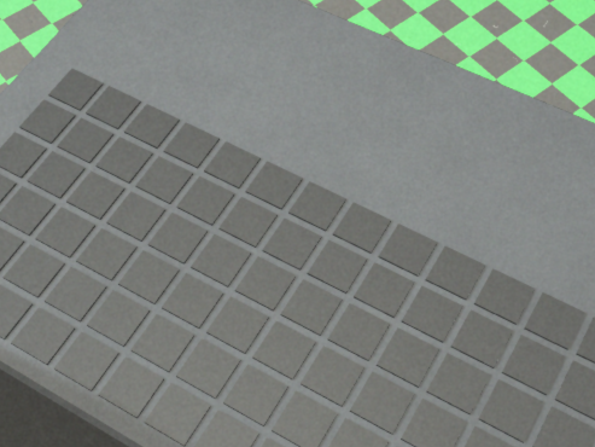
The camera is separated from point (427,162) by 388 mm.
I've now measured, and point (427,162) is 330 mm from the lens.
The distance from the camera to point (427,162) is 330 mm.
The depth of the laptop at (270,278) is 307 mm.
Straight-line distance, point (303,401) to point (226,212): 69 mm.
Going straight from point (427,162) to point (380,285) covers 49 mm.
